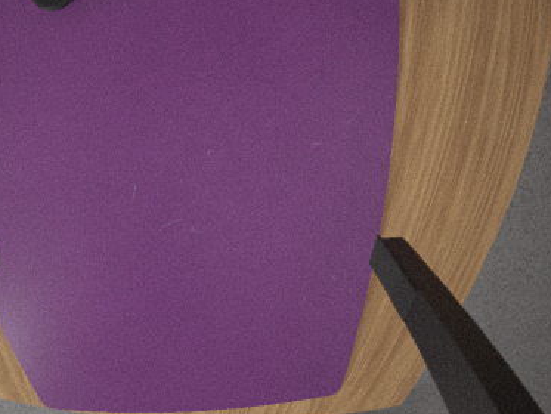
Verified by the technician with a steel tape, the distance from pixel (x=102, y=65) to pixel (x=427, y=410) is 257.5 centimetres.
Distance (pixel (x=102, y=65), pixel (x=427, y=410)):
257.5 centimetres
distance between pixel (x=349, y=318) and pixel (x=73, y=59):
25.7 centimetres
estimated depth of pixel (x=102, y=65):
17.5 centimetres
